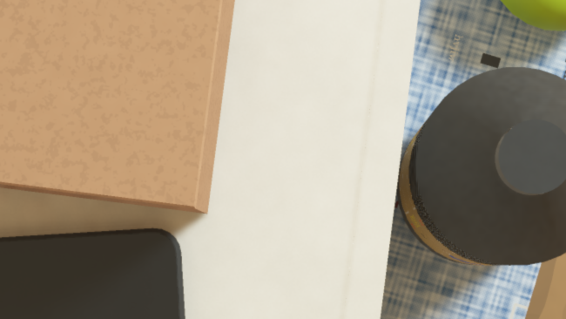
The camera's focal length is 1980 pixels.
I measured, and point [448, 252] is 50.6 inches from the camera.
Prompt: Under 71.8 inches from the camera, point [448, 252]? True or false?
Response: True

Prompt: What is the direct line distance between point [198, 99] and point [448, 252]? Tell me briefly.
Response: Straight line: 14.8 inches.

